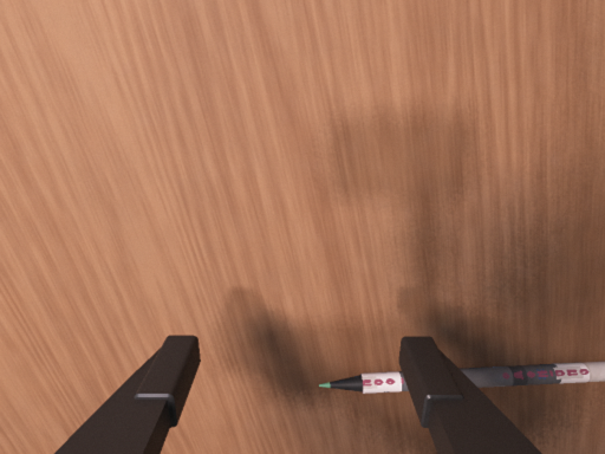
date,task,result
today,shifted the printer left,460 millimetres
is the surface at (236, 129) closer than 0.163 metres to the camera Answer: yes
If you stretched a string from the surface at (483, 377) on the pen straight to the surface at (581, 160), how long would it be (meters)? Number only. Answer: 0.1
